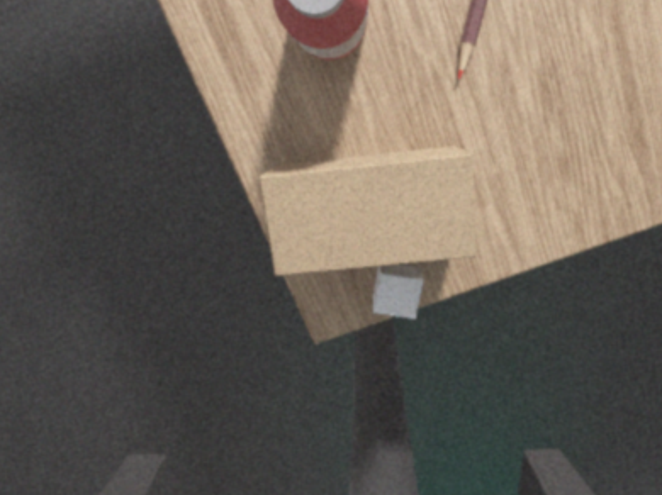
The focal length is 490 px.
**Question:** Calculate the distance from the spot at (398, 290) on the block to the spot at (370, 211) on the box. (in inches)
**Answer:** 3.1 inches

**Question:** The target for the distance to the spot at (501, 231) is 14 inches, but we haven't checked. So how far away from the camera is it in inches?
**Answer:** 14.6 inches

